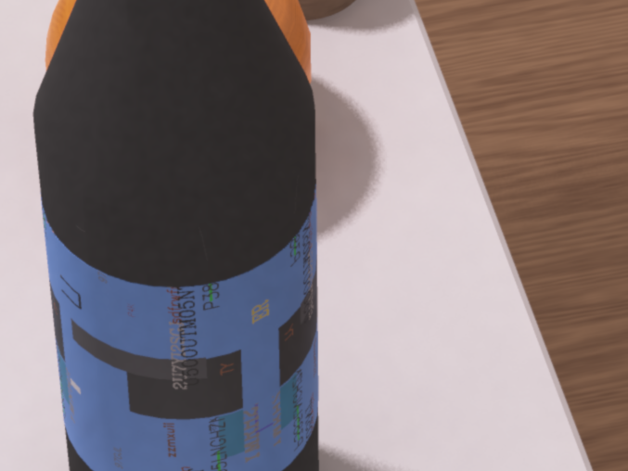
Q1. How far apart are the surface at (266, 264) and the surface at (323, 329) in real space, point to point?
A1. Around 139 mm.

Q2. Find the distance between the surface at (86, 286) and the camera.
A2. 701 mm, roughly.

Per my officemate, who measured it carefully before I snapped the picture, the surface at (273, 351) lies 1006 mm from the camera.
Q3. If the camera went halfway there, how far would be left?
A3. That would be 503 mm.

